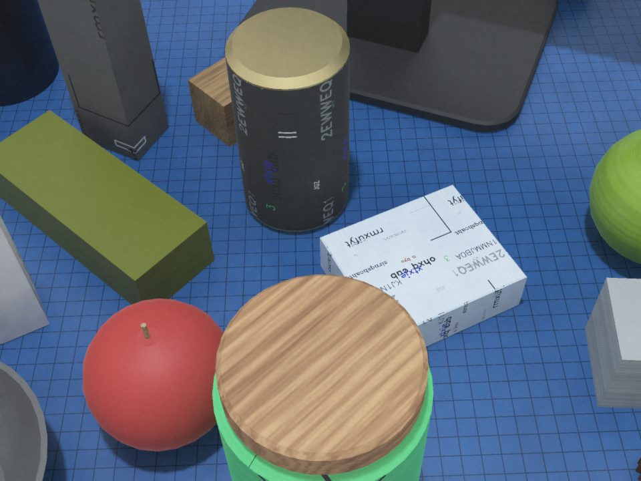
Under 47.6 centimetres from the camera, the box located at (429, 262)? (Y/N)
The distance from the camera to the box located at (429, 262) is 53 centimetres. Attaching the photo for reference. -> N
